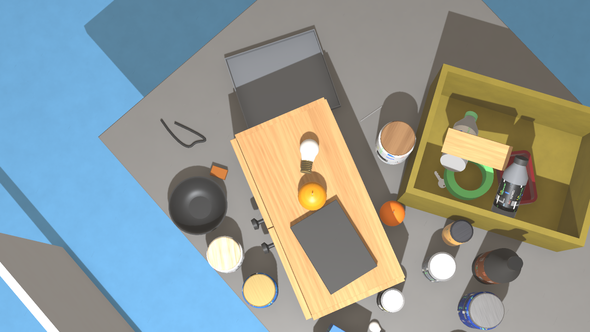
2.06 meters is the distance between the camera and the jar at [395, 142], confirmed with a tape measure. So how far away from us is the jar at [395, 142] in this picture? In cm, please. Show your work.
Depth = 206.0 cm (your figure)
So the depth is 206.0 cm.
